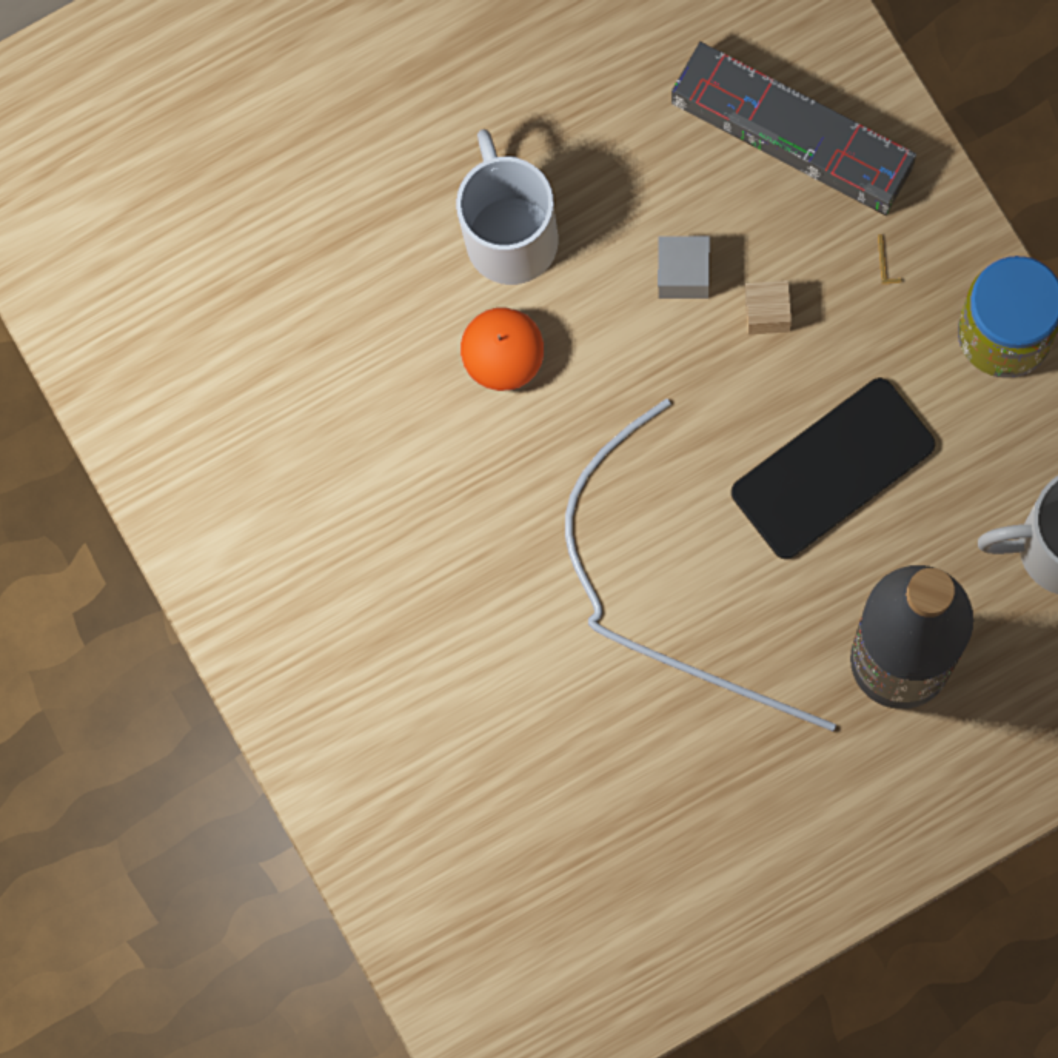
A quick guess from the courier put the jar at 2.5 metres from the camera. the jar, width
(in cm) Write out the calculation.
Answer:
Depth ~ 227.7 cm
Opposite edges: (966, 302), (1057, 332)
Size in pixels = sqrt((1057 - 966)**2 + (332 - 302)**2) = 96 px
Focal length ~ 3110 px
Real size = depth * size in pixels / focal length = 227.7 * 96 / 3110 = 7.0 cm
